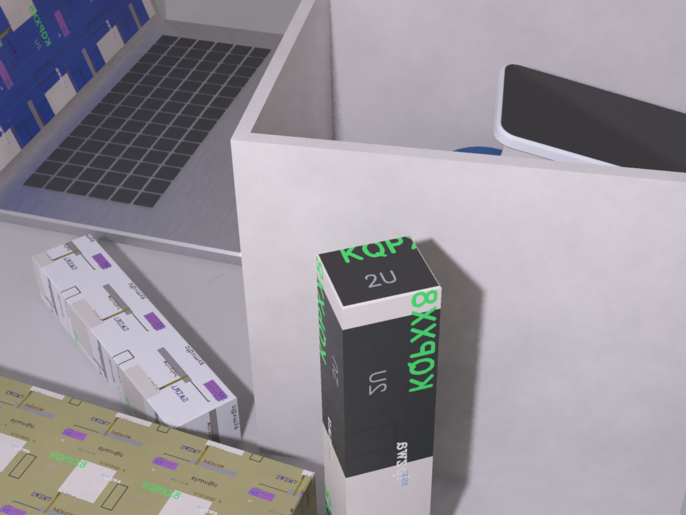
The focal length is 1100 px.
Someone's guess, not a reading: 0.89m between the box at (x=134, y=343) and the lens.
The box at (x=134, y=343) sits 0.68m from the camera.
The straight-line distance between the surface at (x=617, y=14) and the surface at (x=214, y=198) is 0.34m.
